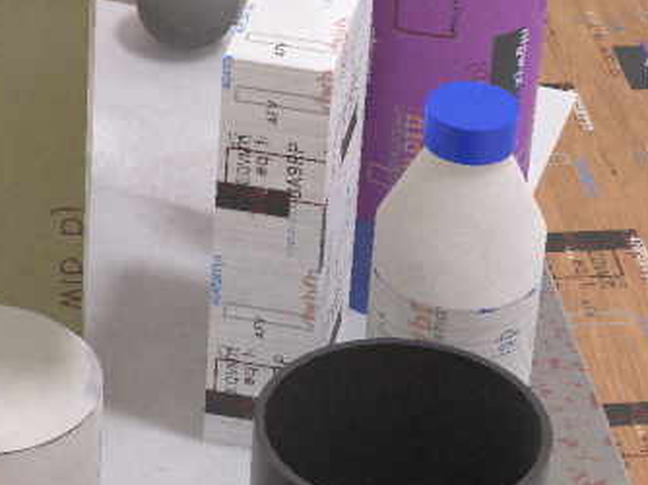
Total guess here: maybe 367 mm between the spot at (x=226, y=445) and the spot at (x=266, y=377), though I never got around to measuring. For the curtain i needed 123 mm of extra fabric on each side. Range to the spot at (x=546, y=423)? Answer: 944 mm
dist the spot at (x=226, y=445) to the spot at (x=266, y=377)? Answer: 34 mm
